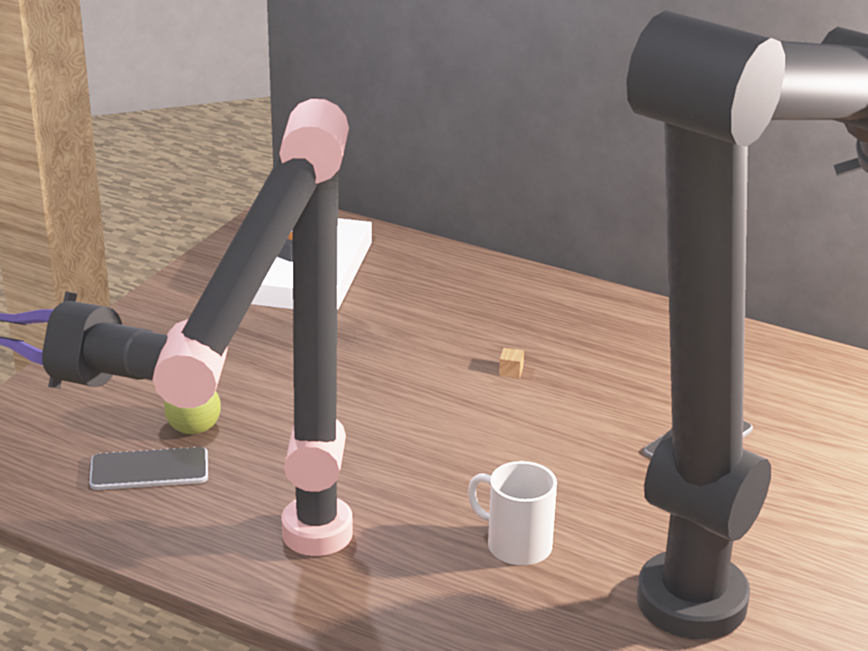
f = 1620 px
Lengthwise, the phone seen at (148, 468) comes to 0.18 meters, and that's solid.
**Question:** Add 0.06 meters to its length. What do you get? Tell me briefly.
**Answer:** It works out to 0.24 meters.

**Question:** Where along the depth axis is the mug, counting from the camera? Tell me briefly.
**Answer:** 2.32 meters from the camera.

